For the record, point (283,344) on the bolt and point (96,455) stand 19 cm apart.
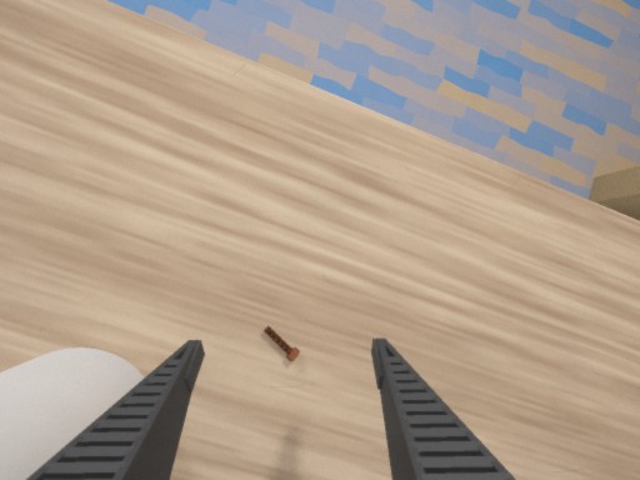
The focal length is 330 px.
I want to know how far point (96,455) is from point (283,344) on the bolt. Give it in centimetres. I get 19 cm.
